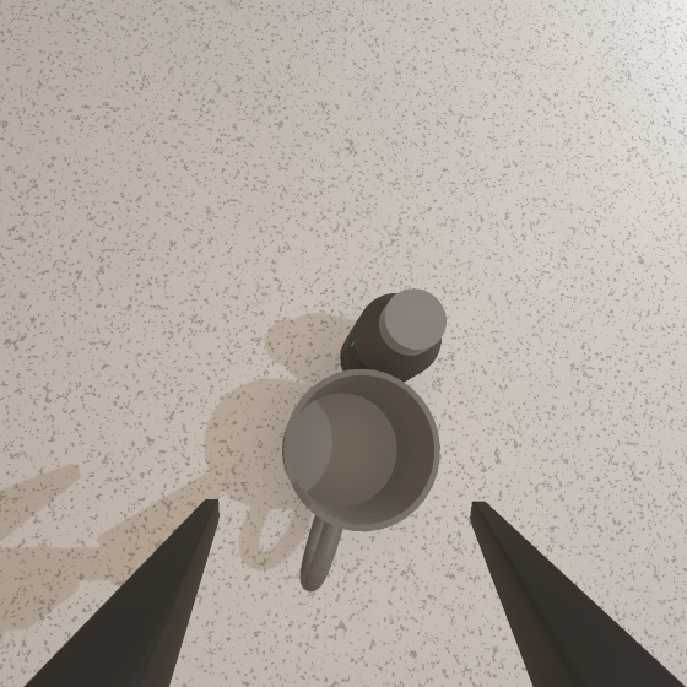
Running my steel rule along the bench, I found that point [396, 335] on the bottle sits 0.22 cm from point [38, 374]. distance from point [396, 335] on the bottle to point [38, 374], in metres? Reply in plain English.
0.22 cm can't be right. It looks like about 0.223m.
